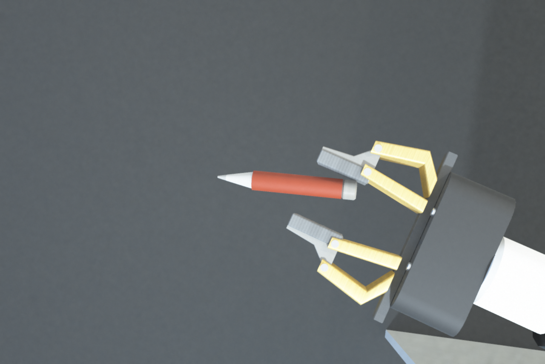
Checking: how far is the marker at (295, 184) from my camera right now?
approximately 32.9 centimetres
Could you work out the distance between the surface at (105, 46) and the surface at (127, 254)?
approximately 55.4 centimetres
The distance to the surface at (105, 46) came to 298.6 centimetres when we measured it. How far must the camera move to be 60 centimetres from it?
238.6 centimetres
